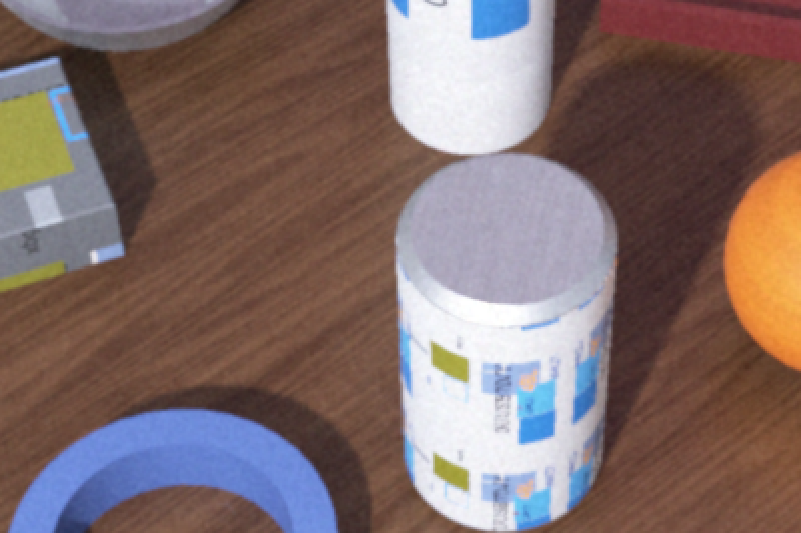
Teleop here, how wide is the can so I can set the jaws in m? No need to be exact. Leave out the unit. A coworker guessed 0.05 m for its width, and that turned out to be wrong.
0.06

